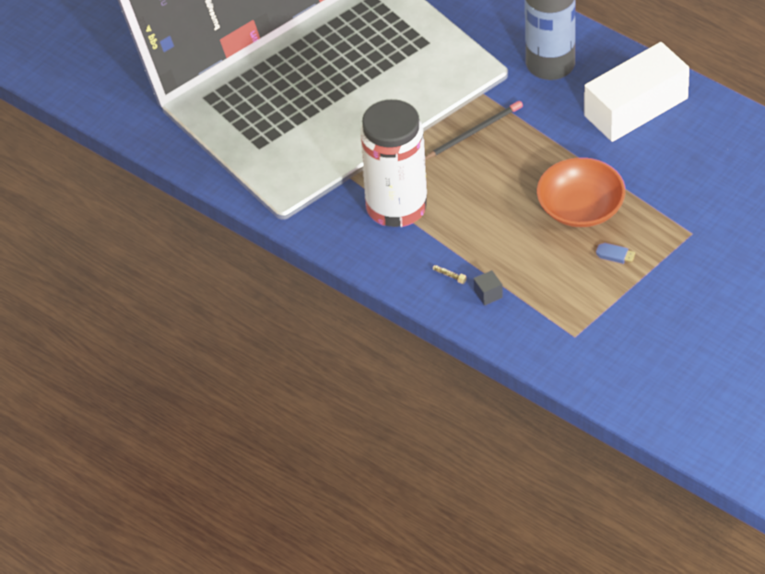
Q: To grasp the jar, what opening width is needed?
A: roughly 0.07 metres
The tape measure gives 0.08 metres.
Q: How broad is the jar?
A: 0.08 metres
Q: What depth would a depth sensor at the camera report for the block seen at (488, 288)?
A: roughly 3.77 metres
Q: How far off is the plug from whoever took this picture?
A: roughly 3.83 metres
